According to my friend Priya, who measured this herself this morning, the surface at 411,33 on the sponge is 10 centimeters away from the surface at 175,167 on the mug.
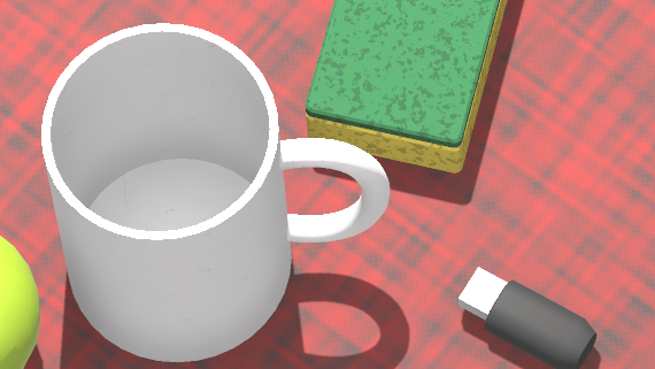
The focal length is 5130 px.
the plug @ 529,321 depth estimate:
184 centimeters
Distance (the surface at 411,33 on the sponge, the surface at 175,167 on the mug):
10 centimeters
